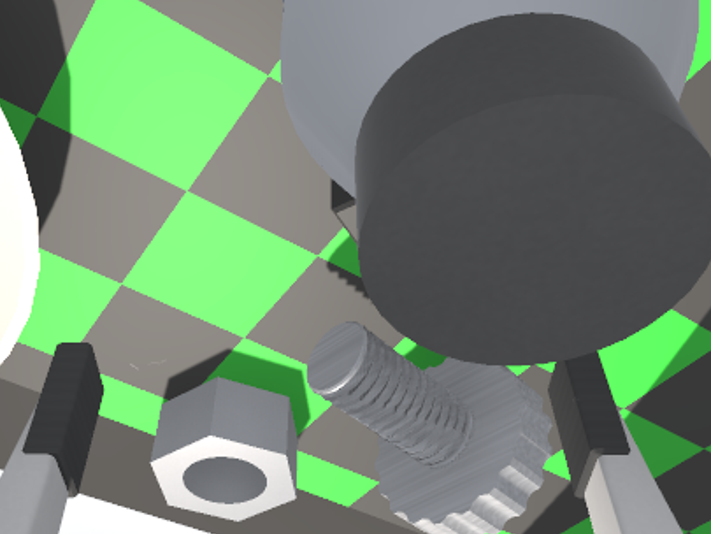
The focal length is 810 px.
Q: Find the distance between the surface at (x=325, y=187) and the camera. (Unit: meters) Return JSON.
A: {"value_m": 0.189}
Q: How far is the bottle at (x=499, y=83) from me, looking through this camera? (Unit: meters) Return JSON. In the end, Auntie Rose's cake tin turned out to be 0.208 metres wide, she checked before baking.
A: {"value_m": 0.061}
